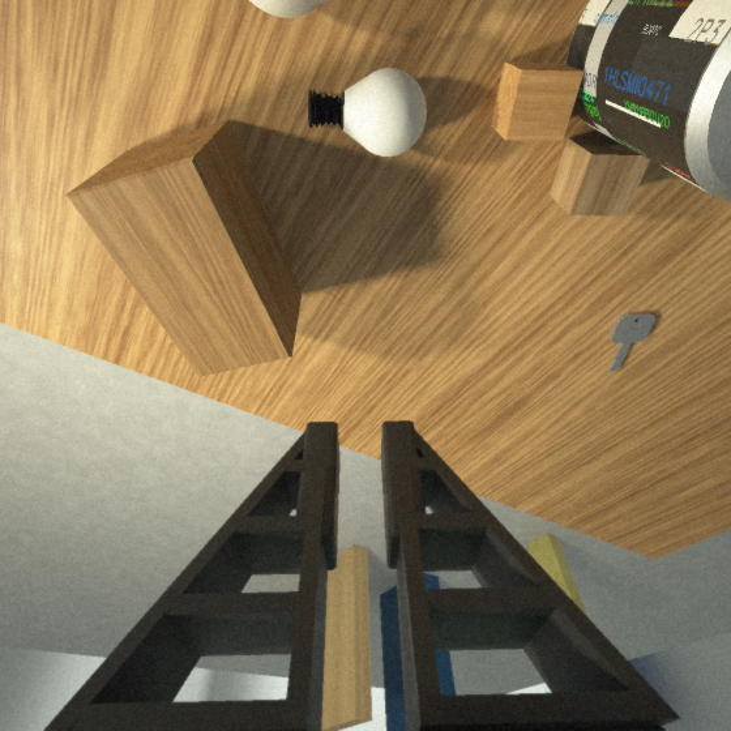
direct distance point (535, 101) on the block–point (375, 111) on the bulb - 7.6 centimeters
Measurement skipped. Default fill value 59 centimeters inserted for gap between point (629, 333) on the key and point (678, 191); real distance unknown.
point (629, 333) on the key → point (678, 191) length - 10.7 centimeters
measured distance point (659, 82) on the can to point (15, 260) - 35.5 centimeters
